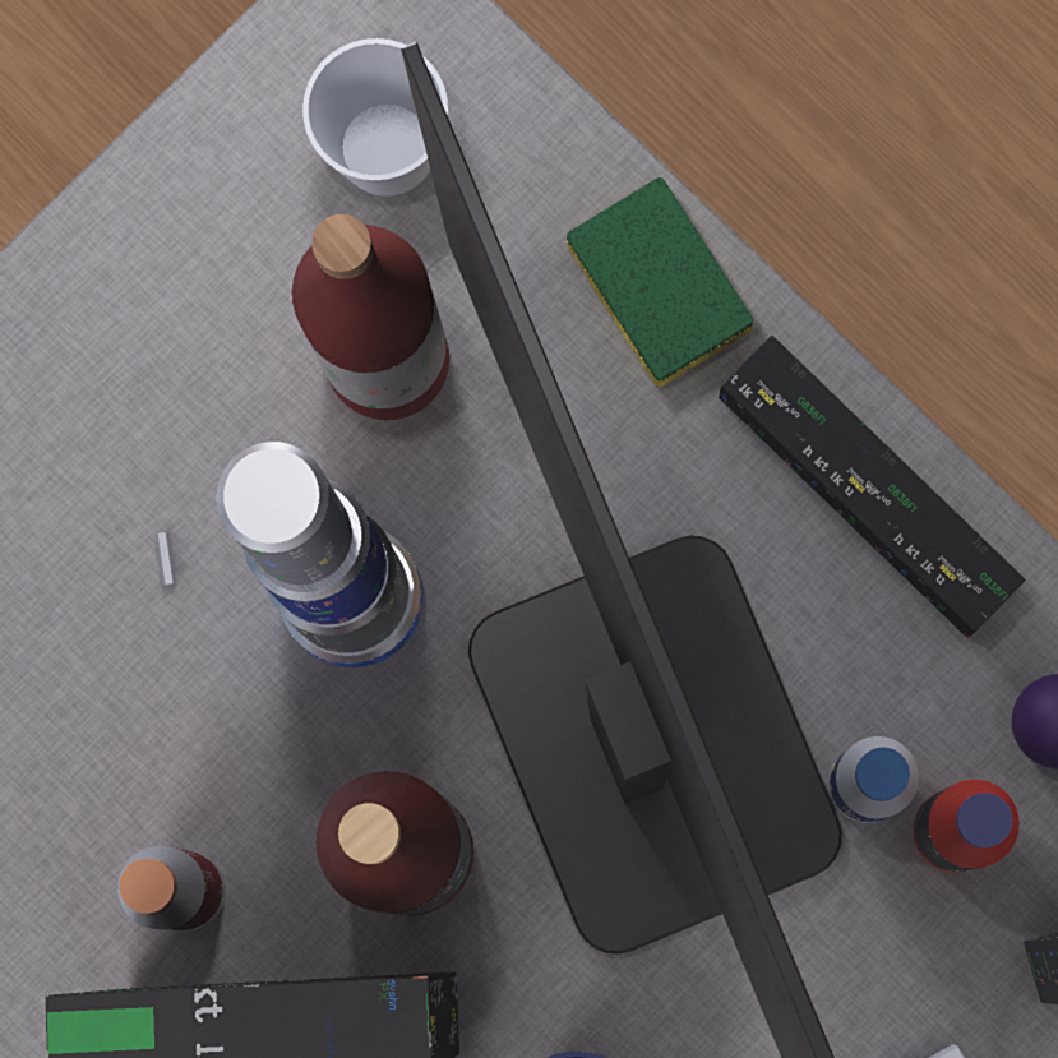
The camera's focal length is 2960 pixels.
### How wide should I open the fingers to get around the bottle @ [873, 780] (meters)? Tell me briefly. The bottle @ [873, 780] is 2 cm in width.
Based on your figure, 0.02 m.

